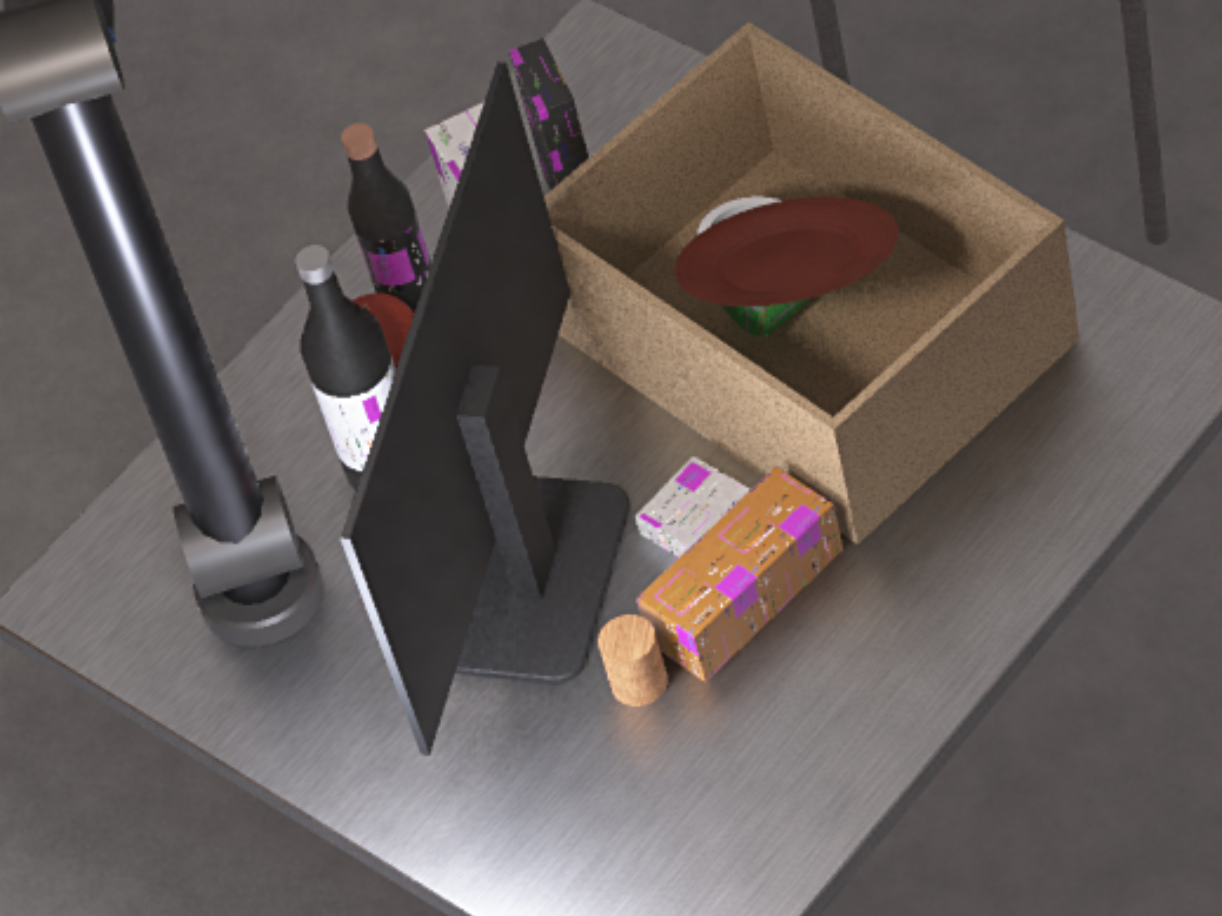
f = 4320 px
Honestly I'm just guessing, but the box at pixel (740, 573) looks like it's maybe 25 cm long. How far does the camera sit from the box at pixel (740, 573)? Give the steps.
Physical size ≈ 19.7 cm
Edges: (661, 649), (820, 496)
Apparent size = √((820 − 661)² + (649 − 496)²) = 221 px
Depth = focal length × physical size ÷ apparent size = 4320 × 19.7 ÷ 221 = 385.1 cm
